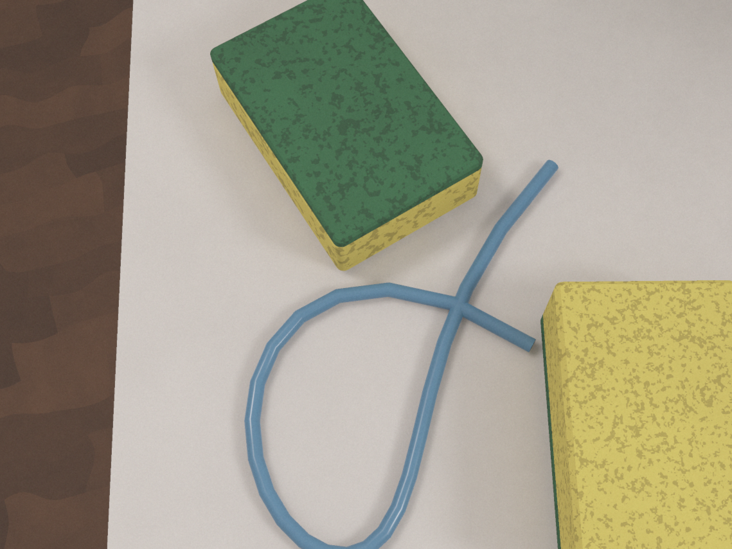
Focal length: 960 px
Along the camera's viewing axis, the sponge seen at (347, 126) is 0.403 m out.
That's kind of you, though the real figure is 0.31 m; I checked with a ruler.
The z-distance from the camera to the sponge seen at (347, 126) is 0.31 m.
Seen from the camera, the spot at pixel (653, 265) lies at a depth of 0.316 m.
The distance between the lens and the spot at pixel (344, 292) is 0.309 m.
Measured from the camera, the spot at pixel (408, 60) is 0.319 m away.
